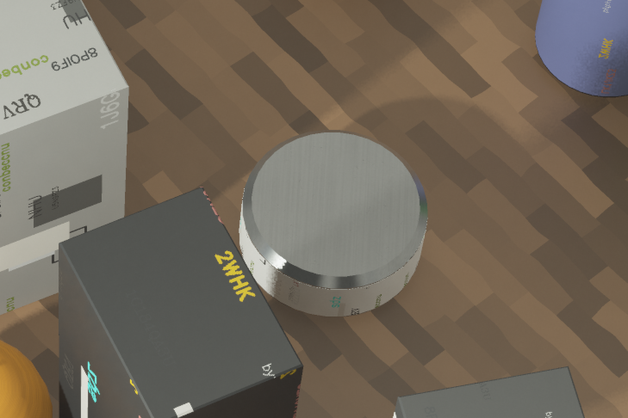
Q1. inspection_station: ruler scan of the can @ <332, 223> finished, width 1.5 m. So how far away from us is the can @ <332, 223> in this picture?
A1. 1.33 m.

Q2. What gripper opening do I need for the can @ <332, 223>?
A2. It looks closer to 0.08 m, so I'd double-check that 1.5 m.

